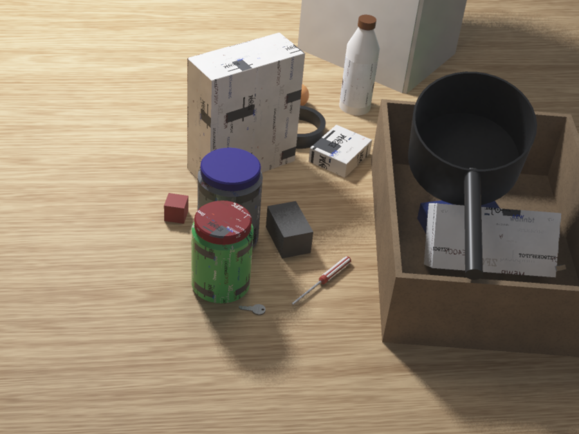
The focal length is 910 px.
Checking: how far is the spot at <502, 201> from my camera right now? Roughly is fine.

145 cm

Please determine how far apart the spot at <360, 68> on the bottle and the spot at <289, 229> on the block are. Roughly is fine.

38 cm

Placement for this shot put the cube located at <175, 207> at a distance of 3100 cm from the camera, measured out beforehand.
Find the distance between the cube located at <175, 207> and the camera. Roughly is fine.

It looks closer to 134 cm, so I'd double-check that 3100 cm.

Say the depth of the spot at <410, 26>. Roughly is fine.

159 cm

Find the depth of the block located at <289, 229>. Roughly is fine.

130 cm

